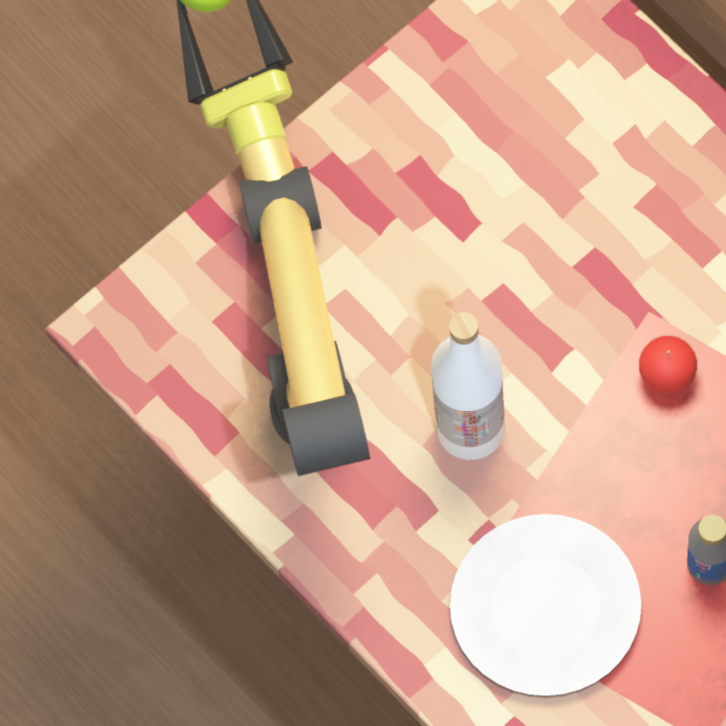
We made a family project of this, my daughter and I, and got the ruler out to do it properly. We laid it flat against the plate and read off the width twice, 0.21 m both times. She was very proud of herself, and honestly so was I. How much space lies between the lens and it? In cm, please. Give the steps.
Real size = 21.0 cm (given)
Edges: (480, 670), (611, 539)
Size in pixels = sqrt((611 - 480)^2 + (670 - 539)^2) = 185 px
Focal length ≈ 4520 px
Distance = focal length * real size / size in pixels = 4520 * 21.0 / 185 = 513.1 cm
